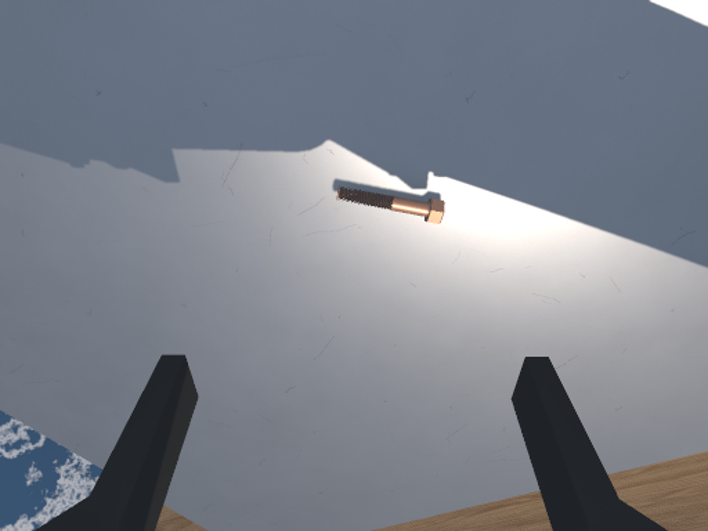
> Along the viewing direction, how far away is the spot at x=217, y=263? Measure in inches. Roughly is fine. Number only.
8
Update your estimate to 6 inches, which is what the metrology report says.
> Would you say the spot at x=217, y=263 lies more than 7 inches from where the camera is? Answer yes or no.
No.
